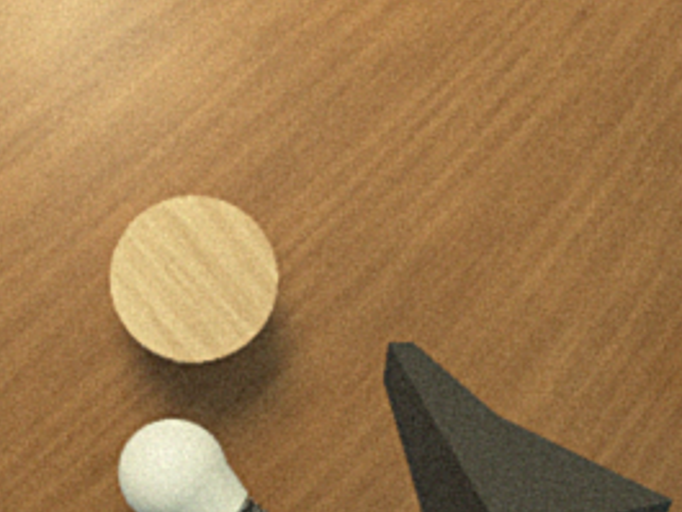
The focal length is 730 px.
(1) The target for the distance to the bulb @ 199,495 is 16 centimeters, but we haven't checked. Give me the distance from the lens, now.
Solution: Around 16.9 centimeters.
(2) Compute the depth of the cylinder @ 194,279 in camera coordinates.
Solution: Around 17.8 centimeters.
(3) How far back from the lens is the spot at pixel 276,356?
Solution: Around 20.4 centimeters.
